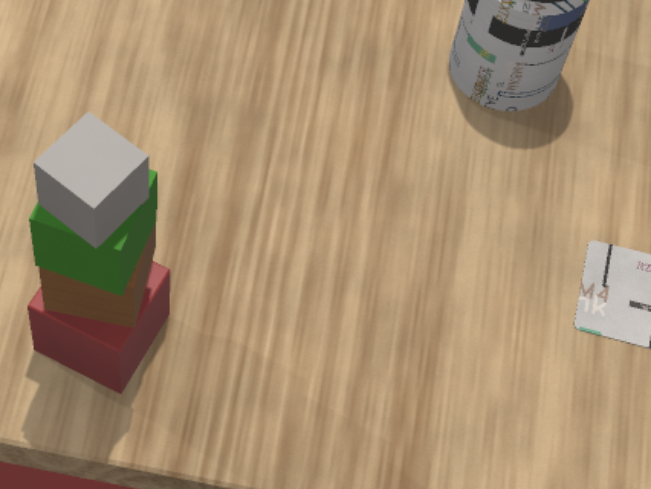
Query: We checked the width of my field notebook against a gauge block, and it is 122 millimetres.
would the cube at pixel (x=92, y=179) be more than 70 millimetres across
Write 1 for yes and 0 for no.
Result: 0
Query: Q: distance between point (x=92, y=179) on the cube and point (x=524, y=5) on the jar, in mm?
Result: 268 millimetres
